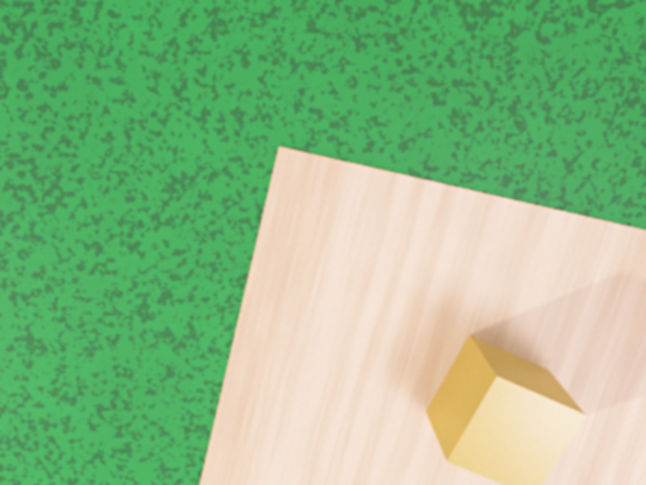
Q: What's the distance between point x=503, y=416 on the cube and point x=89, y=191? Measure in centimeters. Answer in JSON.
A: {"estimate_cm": 22.8}
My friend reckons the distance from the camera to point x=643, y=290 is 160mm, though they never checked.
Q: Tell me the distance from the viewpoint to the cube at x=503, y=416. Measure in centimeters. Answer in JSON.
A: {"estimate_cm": 37.7}
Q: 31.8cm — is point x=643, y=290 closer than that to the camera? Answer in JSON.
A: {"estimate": false}
